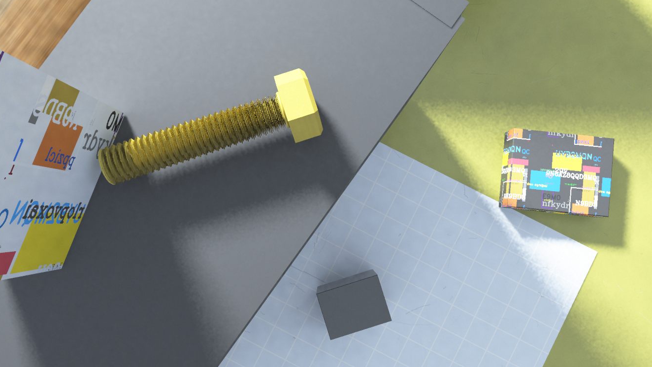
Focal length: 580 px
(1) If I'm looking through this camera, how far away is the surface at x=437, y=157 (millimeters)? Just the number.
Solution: 549
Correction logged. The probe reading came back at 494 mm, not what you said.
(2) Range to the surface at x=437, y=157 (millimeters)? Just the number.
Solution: 494
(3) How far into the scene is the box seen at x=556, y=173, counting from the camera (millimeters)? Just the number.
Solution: 467
